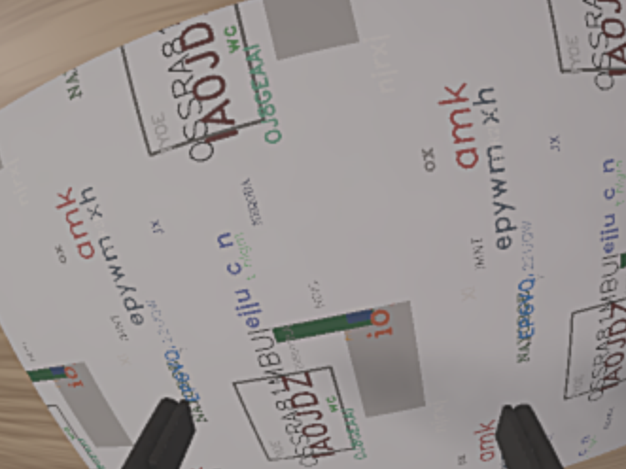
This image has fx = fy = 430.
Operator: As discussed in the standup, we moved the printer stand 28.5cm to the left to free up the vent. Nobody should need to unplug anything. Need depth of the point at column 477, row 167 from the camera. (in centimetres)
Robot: 11.9cm.
